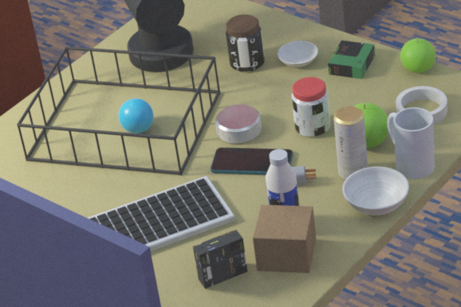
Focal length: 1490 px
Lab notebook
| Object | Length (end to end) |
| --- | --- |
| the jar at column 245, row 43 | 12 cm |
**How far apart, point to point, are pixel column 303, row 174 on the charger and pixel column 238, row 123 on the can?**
21 cm

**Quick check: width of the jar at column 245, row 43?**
7 cm

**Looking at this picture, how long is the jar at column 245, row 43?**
12 cm

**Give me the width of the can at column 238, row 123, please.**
9 cm

